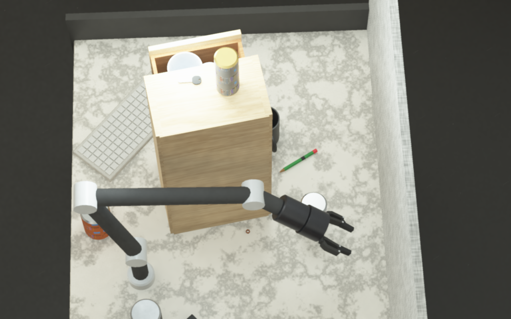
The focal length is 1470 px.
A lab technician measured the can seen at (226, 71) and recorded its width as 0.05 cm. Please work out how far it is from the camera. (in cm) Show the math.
0.05 cm can't be right, so I'll go by the picture.
Actual size ~ 5.1 cm
Edge pixels: (214, 71), (238, 71)
Size in the image = 238 - 214 = 24 px
Depth = focal length * actual size / size in the image = 1470 * 5.1 / 24 = 312.4 cm
